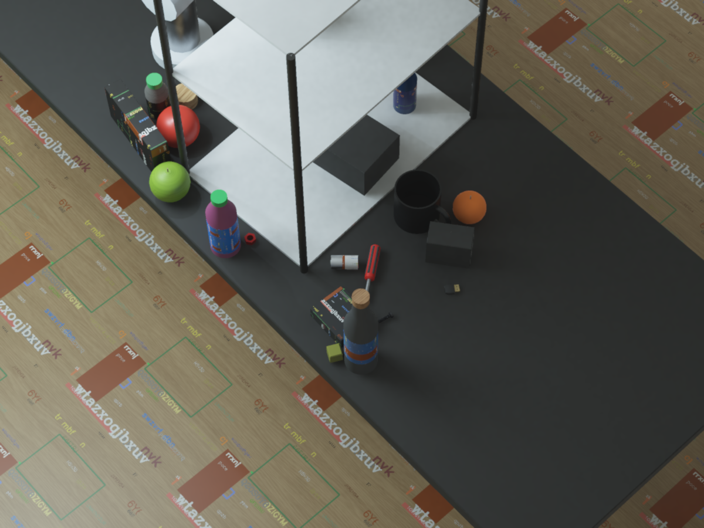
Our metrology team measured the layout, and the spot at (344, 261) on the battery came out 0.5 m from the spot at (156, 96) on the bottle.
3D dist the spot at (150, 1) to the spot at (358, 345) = 0.8 m
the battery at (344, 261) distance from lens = 3.1 m
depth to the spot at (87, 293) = 3.9 m
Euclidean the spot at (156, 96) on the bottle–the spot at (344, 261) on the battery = 0.5 m
